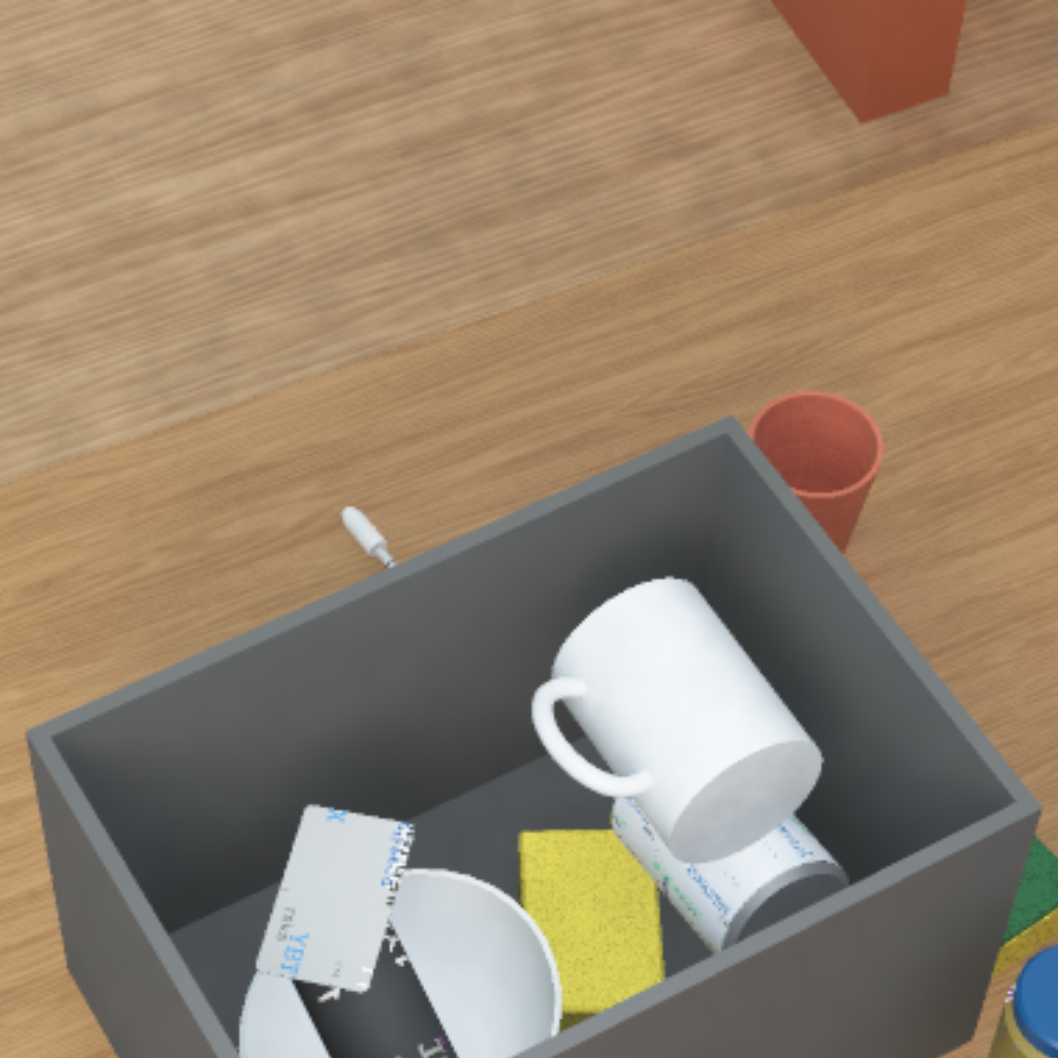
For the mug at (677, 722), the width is 0.4 ft.
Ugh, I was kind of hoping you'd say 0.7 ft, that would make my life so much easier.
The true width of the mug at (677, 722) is 0.4 ft.
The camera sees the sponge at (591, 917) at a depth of 5.3 ft.
